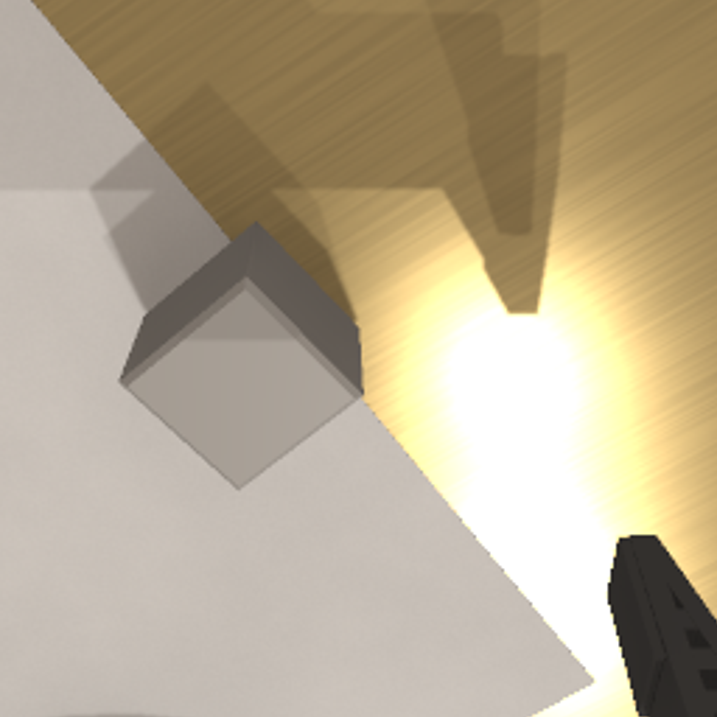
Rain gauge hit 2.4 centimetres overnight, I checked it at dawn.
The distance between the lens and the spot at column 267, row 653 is 22 centimetres.
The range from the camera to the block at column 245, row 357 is 16 centimetres.
